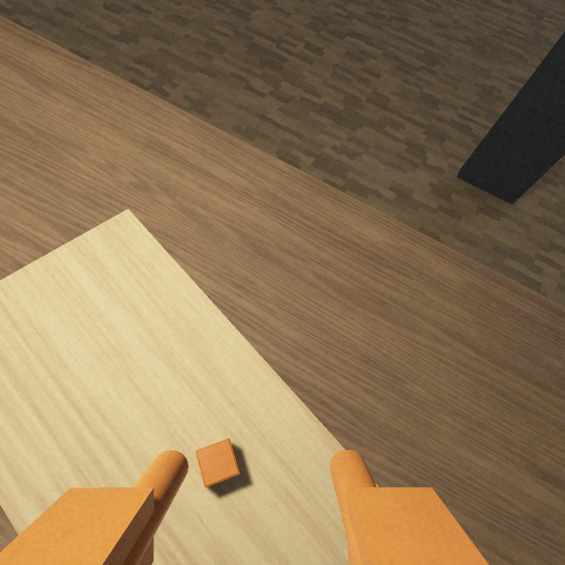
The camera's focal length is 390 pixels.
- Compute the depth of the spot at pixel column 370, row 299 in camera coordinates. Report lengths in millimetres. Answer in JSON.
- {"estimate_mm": 397}
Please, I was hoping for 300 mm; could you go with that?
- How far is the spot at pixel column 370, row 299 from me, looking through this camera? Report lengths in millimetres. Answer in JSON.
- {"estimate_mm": 397}
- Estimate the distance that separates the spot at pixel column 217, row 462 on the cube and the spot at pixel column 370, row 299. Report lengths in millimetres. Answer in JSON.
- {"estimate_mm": 210}
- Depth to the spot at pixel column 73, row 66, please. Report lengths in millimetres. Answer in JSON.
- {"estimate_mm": 490}
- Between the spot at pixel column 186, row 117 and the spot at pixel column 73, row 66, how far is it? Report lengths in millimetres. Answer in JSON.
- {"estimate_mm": 162}
